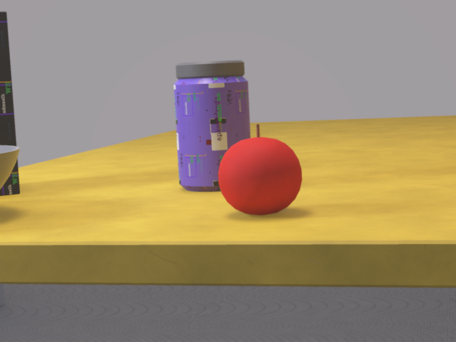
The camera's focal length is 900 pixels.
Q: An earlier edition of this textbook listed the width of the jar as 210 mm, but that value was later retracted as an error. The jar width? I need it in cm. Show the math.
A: Distance from the camera ~ 84.6 cm
Edges: (176, 128), (249, 124)
Apparent span = sqrt((249 - 176)**2 + (128 - 124)**2) = 73 px
True span = distance from the camera * apparent span / focal length = 84.6 * 73 / 900 = 6.9 cm
